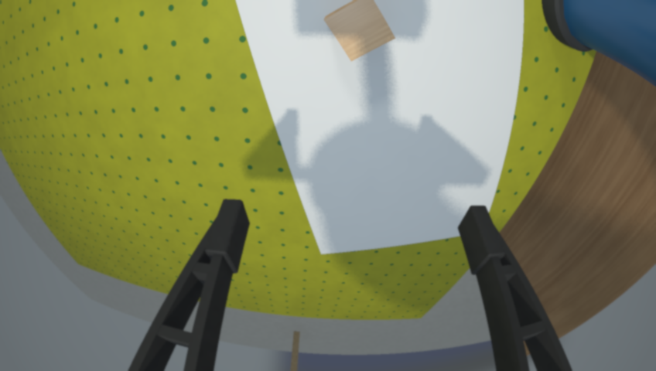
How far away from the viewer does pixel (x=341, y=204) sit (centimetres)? 30.3
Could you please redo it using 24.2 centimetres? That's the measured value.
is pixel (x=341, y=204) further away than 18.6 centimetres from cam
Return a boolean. true
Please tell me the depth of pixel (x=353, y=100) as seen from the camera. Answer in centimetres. 17.5
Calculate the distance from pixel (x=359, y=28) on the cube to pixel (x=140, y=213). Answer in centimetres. 31
